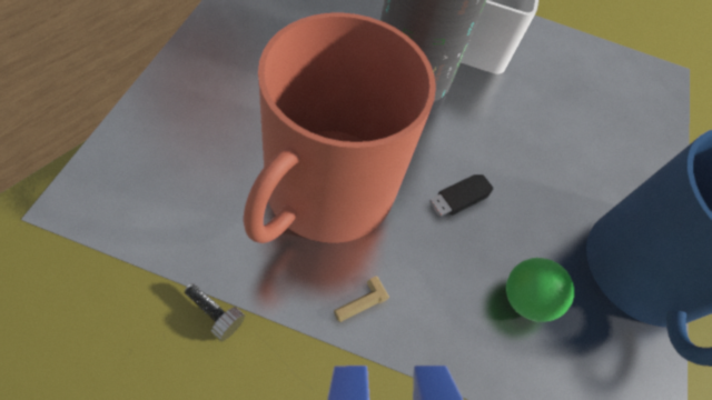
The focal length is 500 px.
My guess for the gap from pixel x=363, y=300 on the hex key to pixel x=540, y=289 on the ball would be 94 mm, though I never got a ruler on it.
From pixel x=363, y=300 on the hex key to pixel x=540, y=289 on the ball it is 103 mm.
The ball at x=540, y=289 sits 287 mm from the camera.
